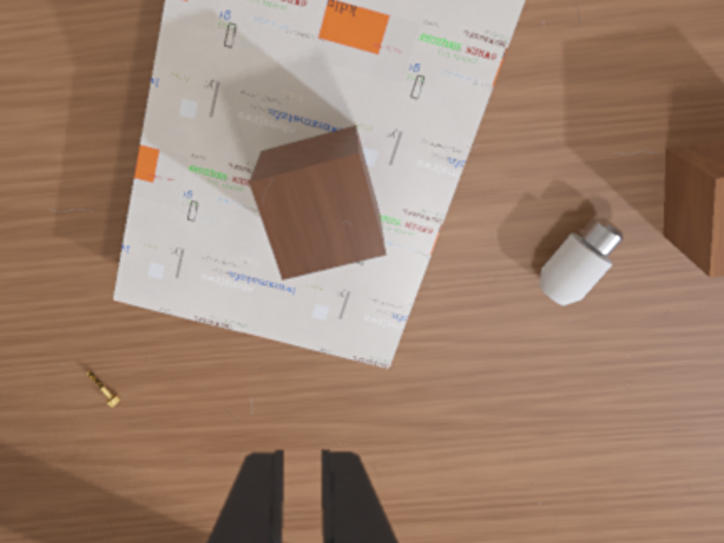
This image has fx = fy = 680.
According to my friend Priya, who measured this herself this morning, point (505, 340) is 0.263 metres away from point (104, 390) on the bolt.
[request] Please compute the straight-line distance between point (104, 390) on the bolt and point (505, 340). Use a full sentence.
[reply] The segment joining point (104, 390) on the bolt and point (505, 340) has a length of 0.263 metres.
